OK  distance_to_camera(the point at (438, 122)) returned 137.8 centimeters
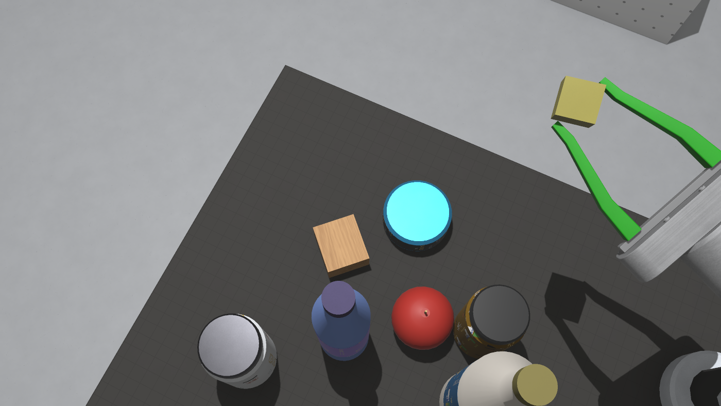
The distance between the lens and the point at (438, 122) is 137.8 centimeters.
